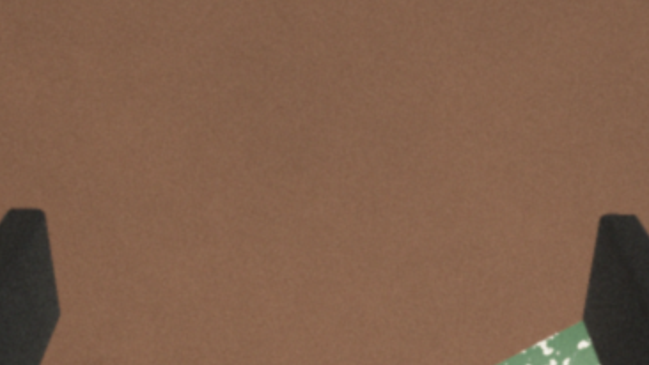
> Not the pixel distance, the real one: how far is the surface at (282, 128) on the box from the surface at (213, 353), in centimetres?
5.9 centimeters
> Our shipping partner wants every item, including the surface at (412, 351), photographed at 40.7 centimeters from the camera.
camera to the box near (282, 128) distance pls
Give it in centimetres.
20.1 centimeters
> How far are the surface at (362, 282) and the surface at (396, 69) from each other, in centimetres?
5.1 centimeters
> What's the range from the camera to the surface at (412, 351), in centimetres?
22.6 centimeters
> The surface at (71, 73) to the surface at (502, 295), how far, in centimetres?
10.7 centimeters
